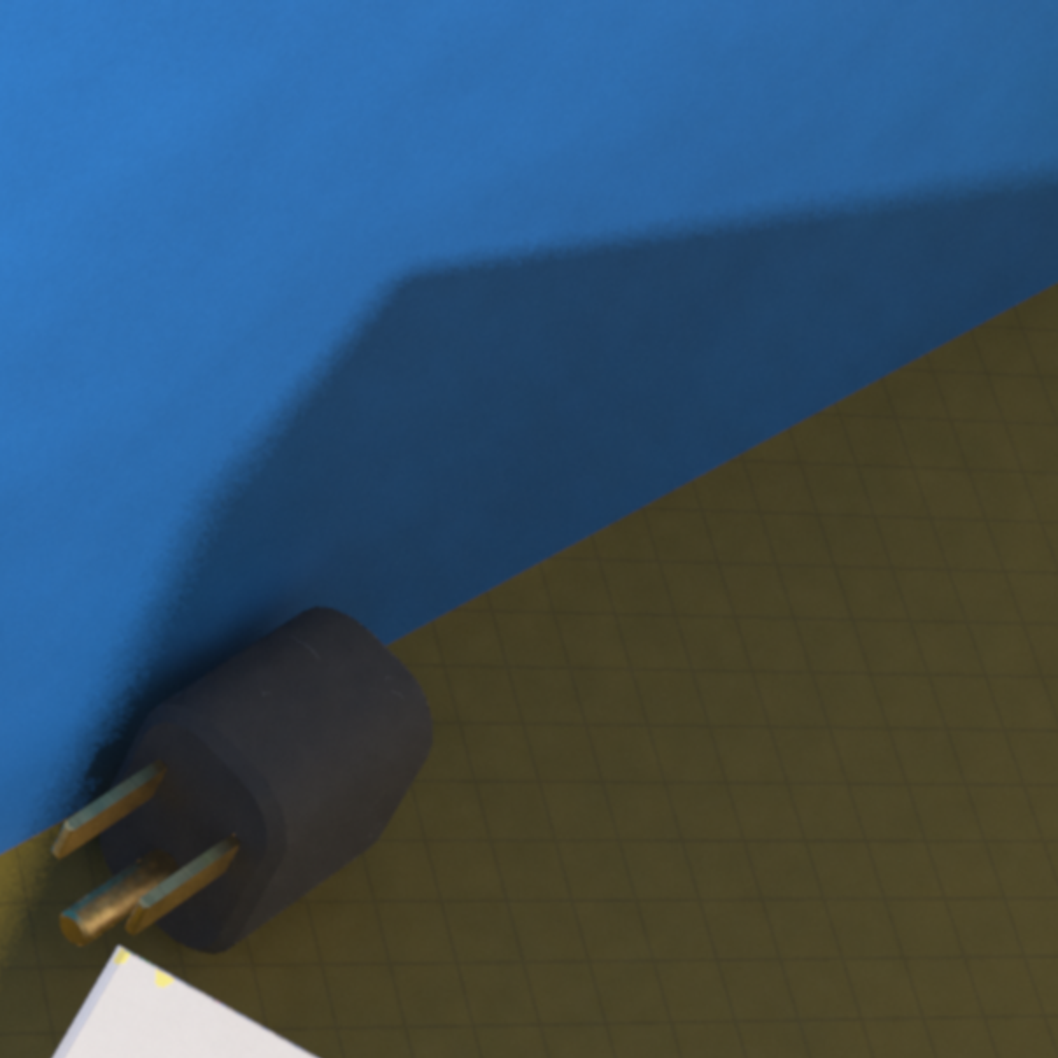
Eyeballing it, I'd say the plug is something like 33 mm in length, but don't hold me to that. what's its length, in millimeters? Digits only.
51

